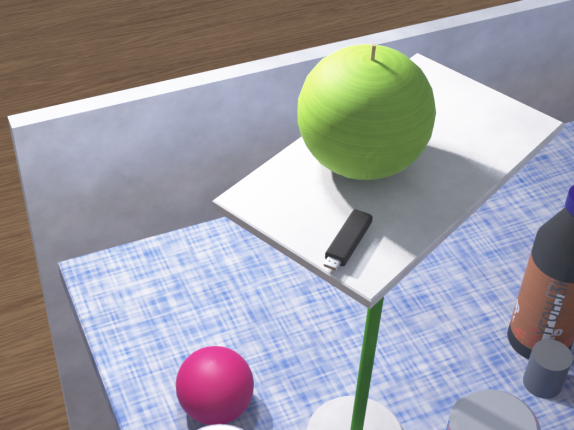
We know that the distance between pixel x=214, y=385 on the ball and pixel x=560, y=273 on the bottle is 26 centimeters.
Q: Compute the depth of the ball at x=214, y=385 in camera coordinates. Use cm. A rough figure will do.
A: ~69 centimeters
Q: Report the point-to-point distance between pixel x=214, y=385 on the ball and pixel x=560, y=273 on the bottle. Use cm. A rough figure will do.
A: 26 centimeters
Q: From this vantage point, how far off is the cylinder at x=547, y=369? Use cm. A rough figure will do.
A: ~73 centimeters
